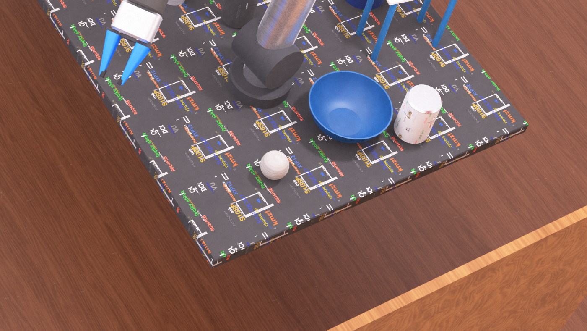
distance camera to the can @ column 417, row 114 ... 2.78 metres
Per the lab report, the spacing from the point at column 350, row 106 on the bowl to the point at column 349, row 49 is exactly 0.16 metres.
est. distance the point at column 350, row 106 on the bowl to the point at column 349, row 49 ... 0.16 metres
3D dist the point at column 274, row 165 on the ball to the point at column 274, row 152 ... 0.03 metres
